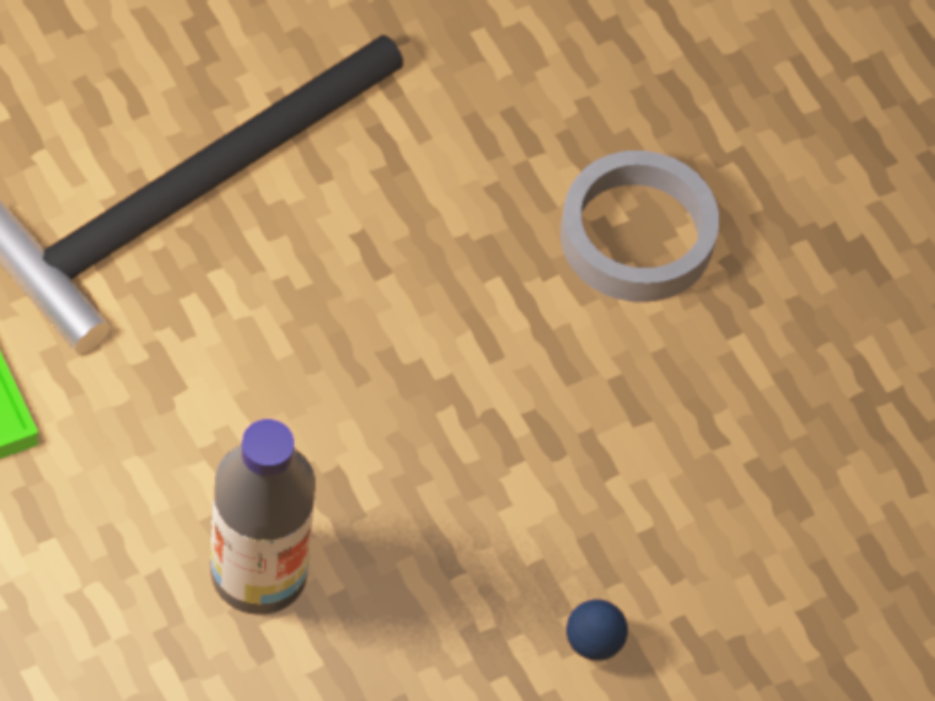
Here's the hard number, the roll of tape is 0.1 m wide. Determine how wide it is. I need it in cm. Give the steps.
Real span = 10.0 cm (given)
No estimate is needed, so the answer is 10.0 cm.
